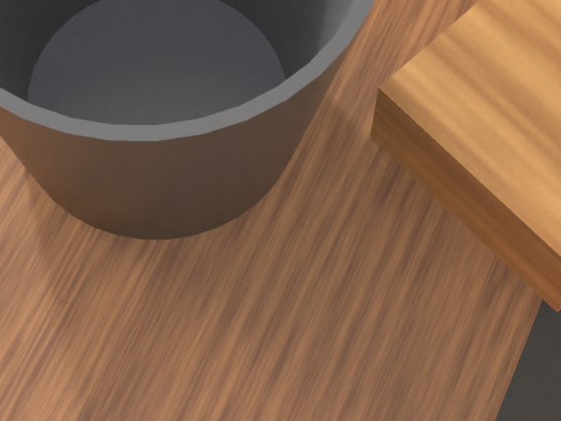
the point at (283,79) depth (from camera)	0.38 metres
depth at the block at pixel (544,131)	0.35 metres
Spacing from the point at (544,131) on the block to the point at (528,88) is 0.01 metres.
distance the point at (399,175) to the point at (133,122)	0.06 metres
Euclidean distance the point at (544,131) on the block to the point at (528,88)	0.01 metres
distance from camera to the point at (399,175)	0.37 metres
